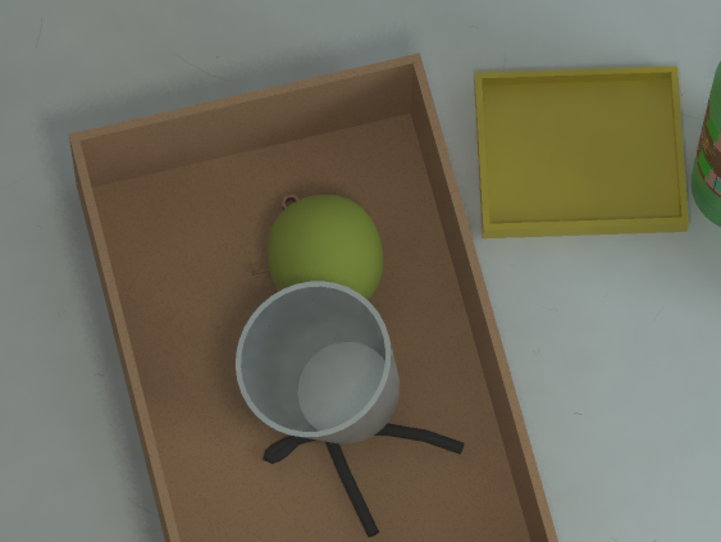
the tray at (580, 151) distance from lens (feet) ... 7.6
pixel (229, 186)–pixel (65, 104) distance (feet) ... 0.4
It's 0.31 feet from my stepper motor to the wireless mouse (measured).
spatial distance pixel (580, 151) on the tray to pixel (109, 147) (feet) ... 0.9
